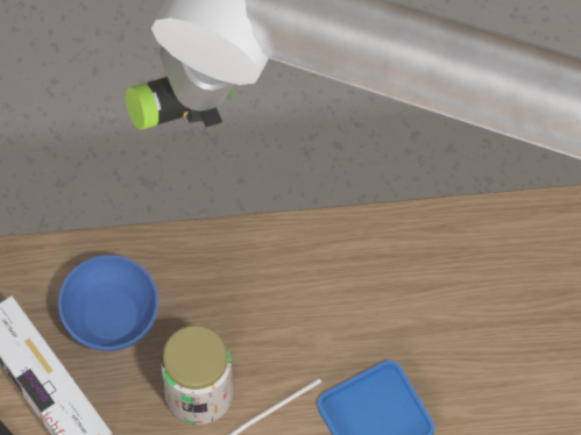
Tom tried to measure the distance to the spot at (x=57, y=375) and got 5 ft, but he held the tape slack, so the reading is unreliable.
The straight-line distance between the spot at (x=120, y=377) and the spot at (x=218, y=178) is 4 ft.
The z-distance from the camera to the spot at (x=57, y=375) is 12 ft.
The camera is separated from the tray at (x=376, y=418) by 12 ft.
